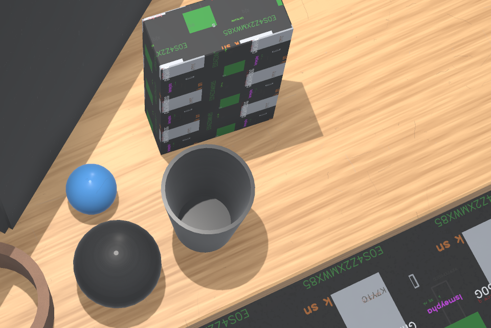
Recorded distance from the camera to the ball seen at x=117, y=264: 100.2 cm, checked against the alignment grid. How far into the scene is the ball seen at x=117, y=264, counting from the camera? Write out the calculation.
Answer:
Distance = 100.2 cm (from the question)
There's nothing to calculate: the depth is 100.2 cm.
